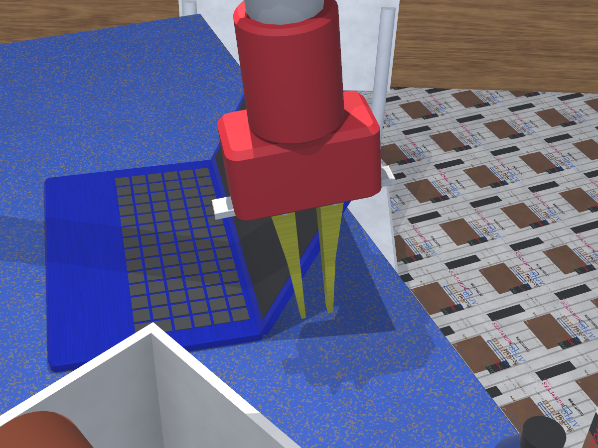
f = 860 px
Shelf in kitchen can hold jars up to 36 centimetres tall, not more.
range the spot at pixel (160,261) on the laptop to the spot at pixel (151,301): 6.2 centimetres.
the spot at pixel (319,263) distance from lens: 92.8 centimetres.
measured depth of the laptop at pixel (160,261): 90.5 centimetres.
